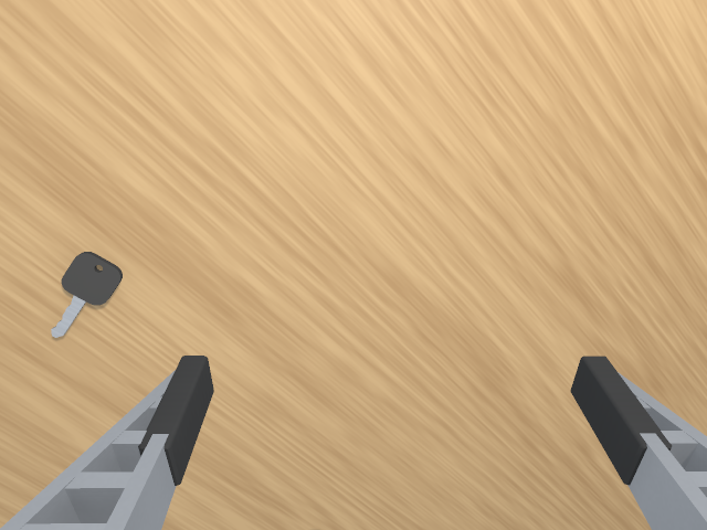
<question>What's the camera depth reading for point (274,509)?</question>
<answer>11.6 inches</answer>
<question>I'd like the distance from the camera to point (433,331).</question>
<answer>11 inches</answer>
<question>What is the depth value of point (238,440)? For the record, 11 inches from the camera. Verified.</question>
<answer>11 inches</answer>
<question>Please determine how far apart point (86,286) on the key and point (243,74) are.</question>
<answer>5.3 inches</answer>
